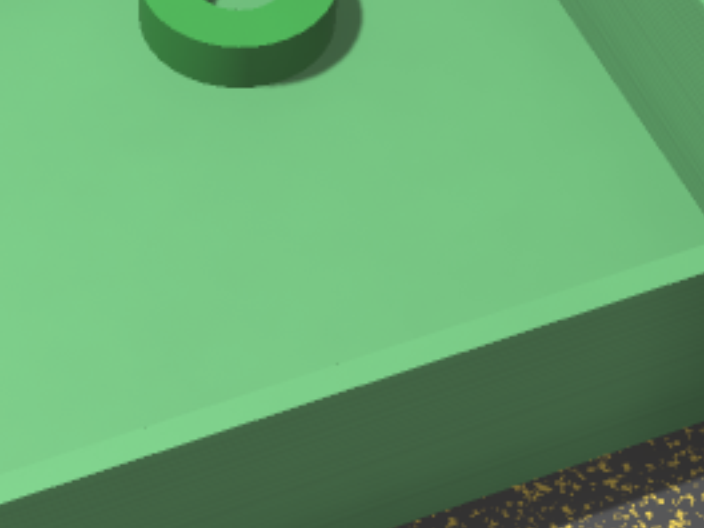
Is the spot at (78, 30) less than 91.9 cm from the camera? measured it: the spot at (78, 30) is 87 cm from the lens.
yes
